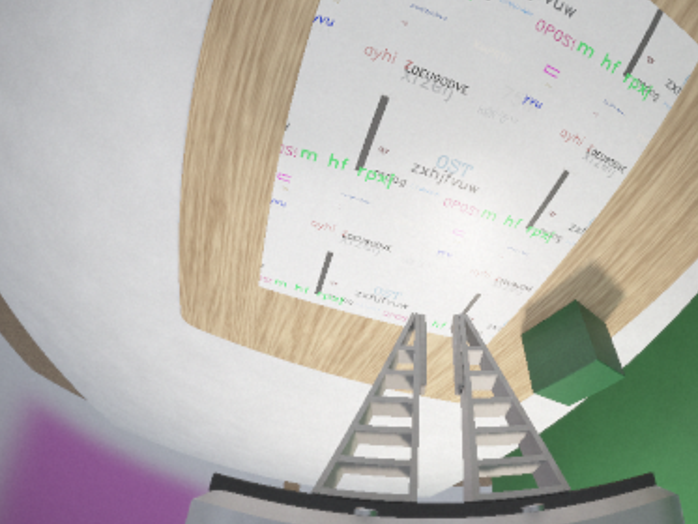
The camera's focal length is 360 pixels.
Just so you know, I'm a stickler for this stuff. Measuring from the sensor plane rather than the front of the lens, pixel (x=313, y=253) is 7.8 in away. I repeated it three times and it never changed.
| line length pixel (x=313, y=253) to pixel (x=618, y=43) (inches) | 7.1 |
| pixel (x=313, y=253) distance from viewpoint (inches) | 7.8 |
